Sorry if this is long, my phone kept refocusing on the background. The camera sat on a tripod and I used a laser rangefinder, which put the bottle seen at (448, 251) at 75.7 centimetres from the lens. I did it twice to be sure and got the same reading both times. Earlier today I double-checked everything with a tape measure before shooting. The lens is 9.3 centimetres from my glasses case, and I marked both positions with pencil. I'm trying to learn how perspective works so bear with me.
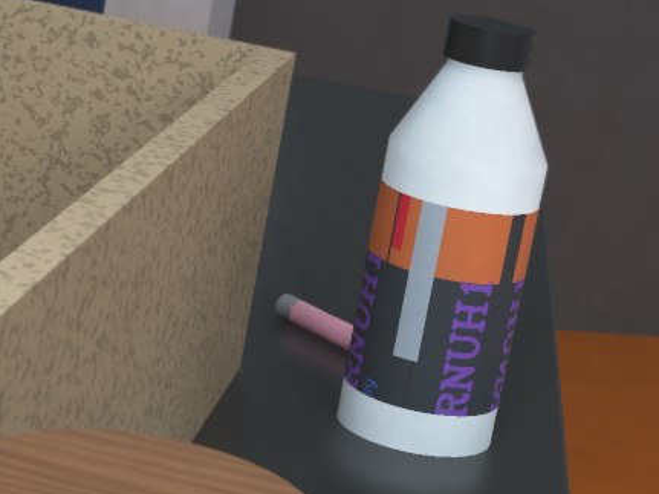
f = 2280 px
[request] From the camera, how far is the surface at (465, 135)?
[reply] 75.3 centimetres
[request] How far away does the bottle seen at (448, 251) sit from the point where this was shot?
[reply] 75.7 centimetres
